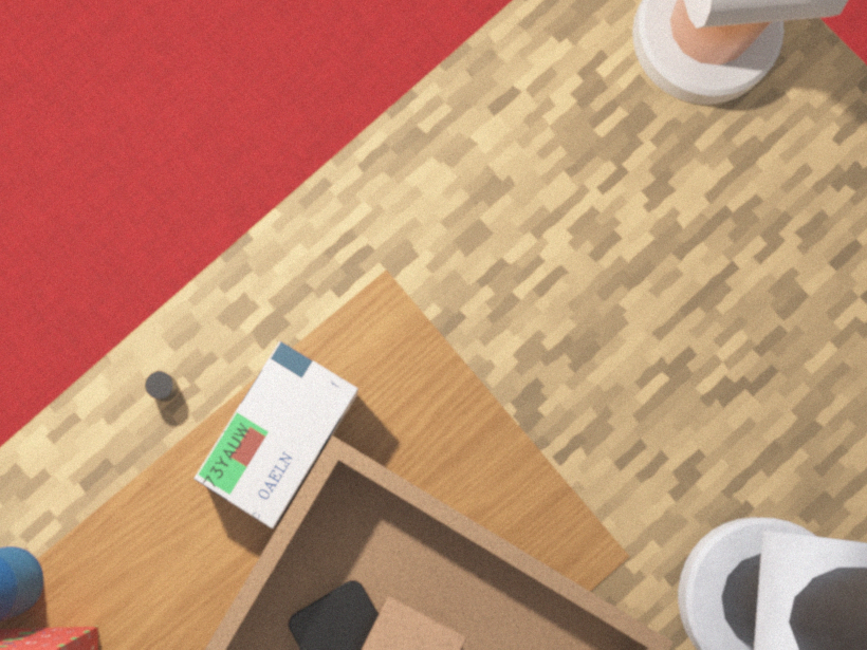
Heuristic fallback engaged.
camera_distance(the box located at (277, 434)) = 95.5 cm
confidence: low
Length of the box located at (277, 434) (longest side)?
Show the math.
Distance ≈ 112.9 cm
Edges: (234, 503), (320, 366)
Size in the image = √((320 - 234)² + (503 - 366)²) = 162 px
Focal length ≈ 1460 px
Physical size = distance × size in the image / focal length = 112.9 × 162 / 1460 = 12.5 cm
